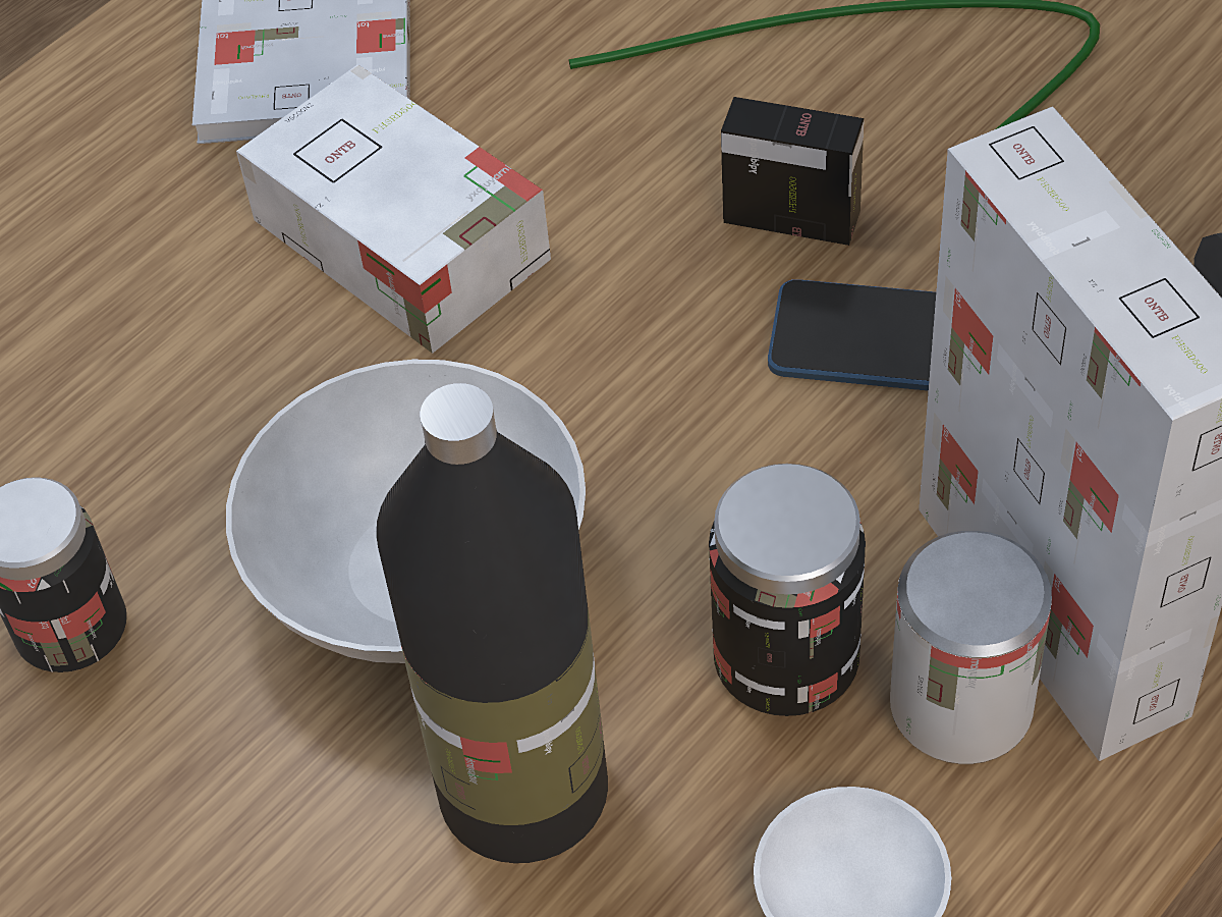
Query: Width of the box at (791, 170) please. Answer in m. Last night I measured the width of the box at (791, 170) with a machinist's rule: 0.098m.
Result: 0.098m
